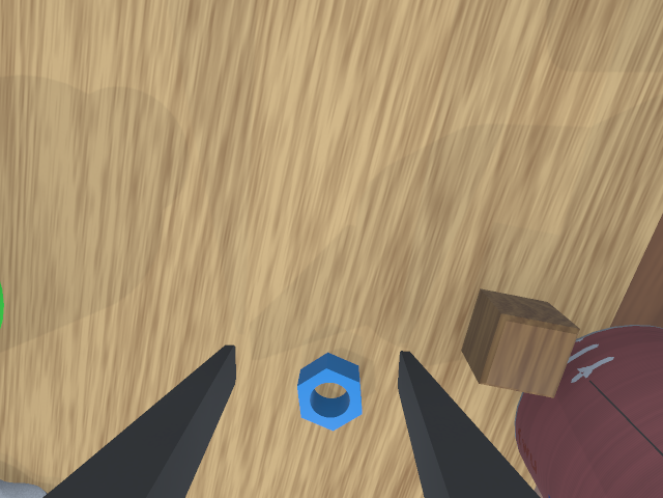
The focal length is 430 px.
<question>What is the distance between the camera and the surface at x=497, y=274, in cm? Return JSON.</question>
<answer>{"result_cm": 13}</answer>
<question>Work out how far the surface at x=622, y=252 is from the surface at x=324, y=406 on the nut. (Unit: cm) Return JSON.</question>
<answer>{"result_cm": 10.3}</answer>
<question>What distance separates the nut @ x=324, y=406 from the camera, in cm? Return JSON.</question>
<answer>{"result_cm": 13.9}</answer>
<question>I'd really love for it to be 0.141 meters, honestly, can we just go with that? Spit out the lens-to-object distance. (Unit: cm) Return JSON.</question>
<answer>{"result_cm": 13.9}</answer>
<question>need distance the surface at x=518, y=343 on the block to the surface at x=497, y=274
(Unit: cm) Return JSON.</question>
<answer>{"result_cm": 2.5}</answer>
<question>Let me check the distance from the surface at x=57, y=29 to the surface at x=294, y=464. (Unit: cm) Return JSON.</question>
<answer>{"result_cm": 15.3}</answer>
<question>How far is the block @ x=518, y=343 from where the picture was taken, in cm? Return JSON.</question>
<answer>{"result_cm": 11.3}</answer>
